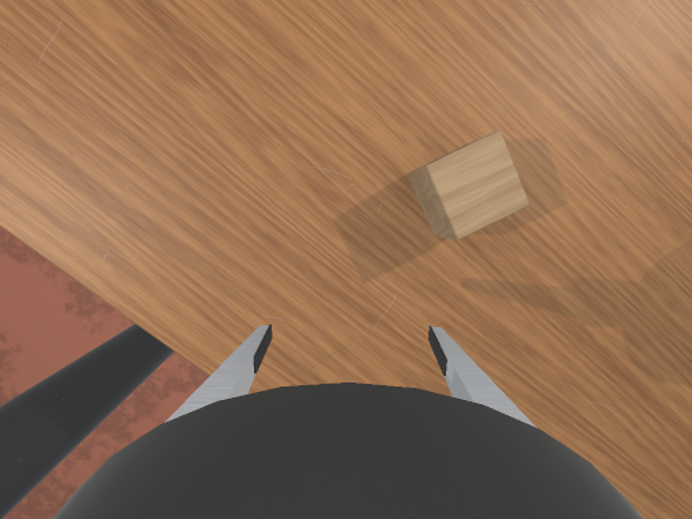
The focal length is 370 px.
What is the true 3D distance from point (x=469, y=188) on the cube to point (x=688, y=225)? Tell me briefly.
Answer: The distance from point (x=469, y=188) on the cube to point (x=688, y=225) is 176 millimetres.
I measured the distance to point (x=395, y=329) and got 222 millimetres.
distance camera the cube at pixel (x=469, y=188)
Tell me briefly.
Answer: The camera is separated from the cube at pixel (x=469, y=188) by 174 millimetres.
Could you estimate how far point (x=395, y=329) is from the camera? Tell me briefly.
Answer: The range from the camera to point (x=395, y=329) is 222 millimetres.
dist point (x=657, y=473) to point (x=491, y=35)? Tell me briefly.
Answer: The straight-line distance between point (x=657, y=473) and point (x=491, y=35) is 303 millimetres.
